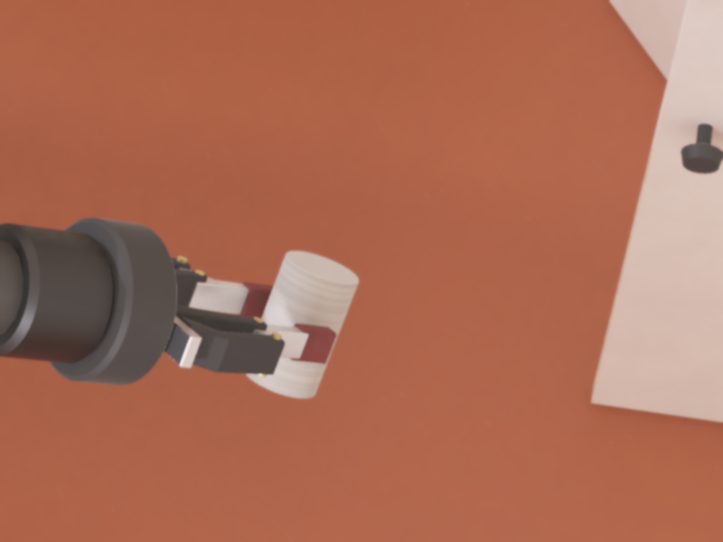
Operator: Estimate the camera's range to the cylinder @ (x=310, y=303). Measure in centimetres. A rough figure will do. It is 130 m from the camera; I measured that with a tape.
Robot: That 130 m doesn't fit this picture. I'd estimate 126 cm.
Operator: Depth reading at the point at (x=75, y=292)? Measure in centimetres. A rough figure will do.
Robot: Approximately 116 cm.
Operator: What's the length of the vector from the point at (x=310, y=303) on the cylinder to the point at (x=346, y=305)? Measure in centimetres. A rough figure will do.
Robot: Approximately 2 cm.
